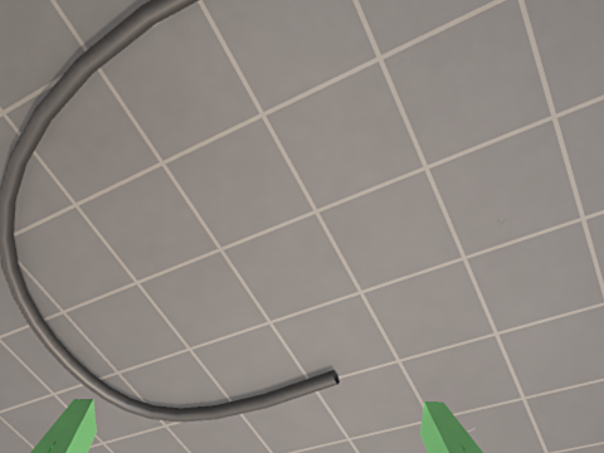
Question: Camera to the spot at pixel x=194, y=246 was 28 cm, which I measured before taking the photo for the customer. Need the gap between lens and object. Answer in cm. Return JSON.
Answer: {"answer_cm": 28}

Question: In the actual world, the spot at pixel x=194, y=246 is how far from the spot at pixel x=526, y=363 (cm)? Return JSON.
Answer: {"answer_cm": 19.9}

